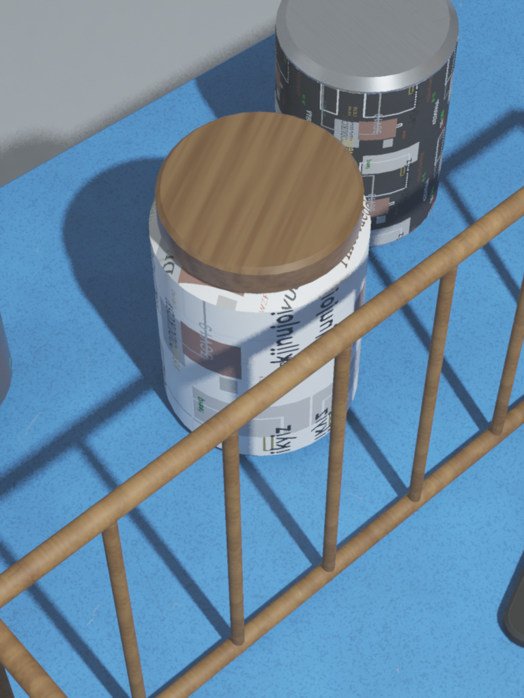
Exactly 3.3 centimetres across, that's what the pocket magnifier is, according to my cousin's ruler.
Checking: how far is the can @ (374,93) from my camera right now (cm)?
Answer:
65.2cm
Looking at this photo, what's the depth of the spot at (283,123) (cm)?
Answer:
61.2cm
